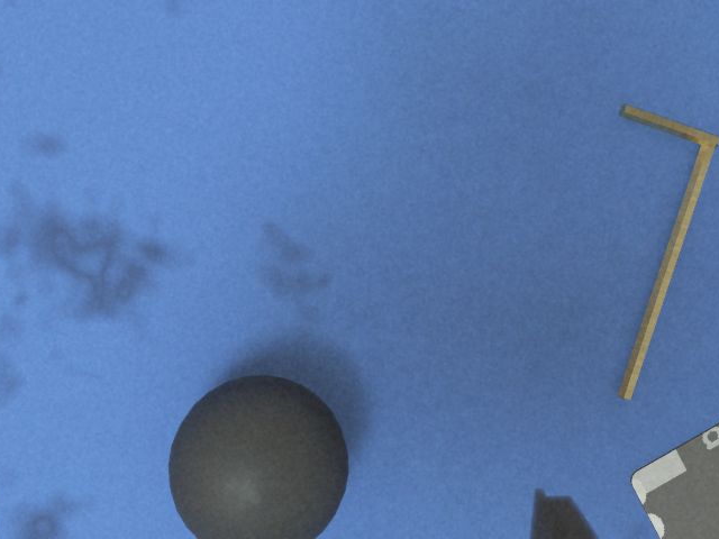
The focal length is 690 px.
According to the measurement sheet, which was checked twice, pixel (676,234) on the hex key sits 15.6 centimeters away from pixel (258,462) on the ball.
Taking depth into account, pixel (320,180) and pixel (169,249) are 5.4 centimeters apart.
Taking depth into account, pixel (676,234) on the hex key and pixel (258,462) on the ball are 15.6 centimeters apart.
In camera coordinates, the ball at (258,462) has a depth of 17.5 centimeters.
